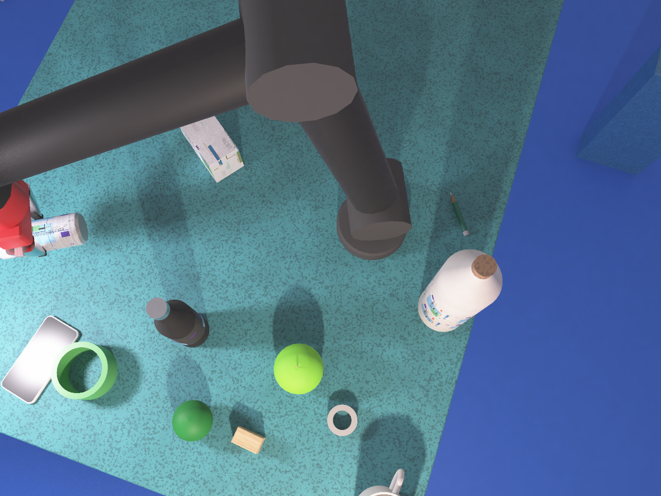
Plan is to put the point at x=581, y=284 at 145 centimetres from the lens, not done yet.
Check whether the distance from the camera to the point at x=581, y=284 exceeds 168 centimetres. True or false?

true

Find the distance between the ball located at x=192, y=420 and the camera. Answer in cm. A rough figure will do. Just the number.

96

